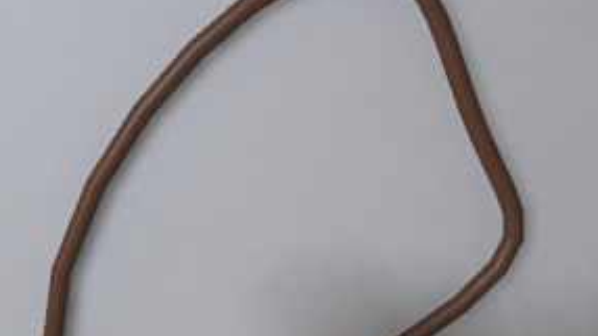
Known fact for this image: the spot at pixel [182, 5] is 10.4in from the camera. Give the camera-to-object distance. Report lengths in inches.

10.4

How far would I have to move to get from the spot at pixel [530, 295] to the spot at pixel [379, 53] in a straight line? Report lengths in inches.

3.9

